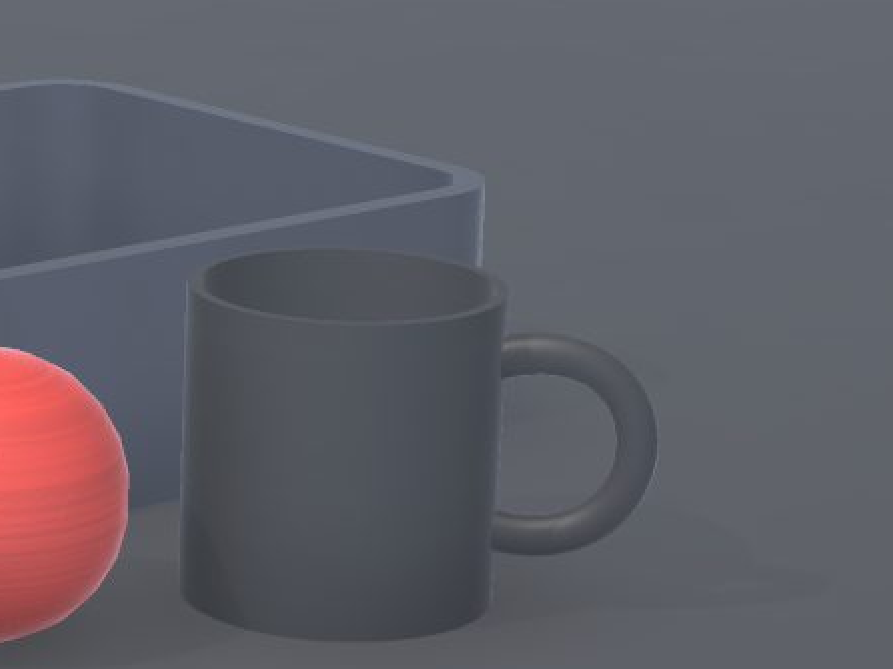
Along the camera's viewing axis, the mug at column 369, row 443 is 34 inches out.
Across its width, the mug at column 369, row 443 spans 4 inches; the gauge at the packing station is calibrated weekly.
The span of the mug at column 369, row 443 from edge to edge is 4 inches.
